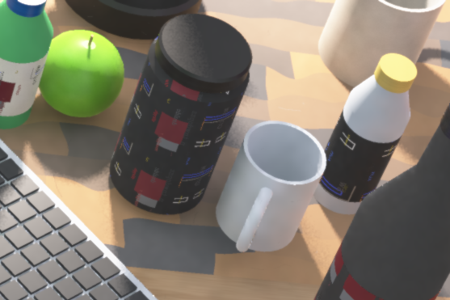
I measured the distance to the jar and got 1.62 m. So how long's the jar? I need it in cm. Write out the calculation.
Depth = 162.0 cm (your figure)
Edges: (141, 209), (217, 19)
Size in the image = sqrt((217 - 141)^2 + (209 - 19)^2) = 205 px
Focal length ≈ 2060 px
Actual size = depth * size in the image / focal length = 162.0 * 205 / 2060 = 16.1 cm
